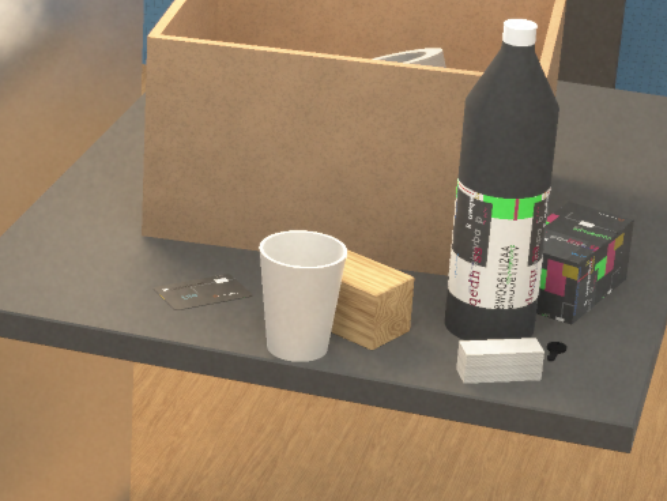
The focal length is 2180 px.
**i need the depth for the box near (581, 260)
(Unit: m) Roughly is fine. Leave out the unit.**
2.1

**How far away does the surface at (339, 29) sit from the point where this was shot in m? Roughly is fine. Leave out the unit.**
2.5

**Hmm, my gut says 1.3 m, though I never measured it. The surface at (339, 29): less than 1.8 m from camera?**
no

